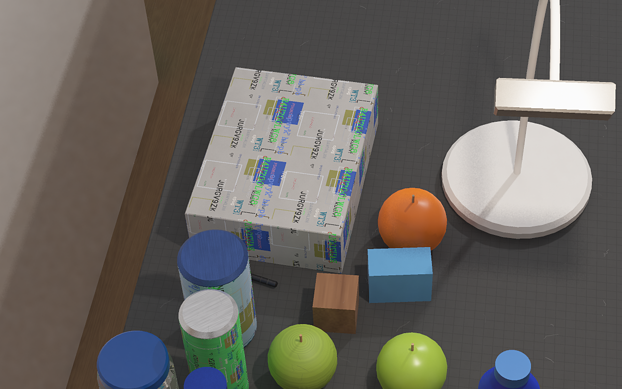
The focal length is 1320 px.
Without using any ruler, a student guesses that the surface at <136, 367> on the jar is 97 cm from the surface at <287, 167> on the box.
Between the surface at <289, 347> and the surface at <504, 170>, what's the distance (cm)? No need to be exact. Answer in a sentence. The direct distance between the surface at <289, 347> and the surface at <504, 170> works out to 33 cm.
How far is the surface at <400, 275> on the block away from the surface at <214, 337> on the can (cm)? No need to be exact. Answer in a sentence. The Euclidean distance from the surface at <400, 275> on the block to the surface at <214, 337> on the can measures 22 cm.
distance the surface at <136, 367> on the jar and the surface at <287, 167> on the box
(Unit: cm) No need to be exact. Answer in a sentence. A string stretched from the surface at <136, 367> on the jar to the surface at <287, 167> on the box would measure 30 cm.
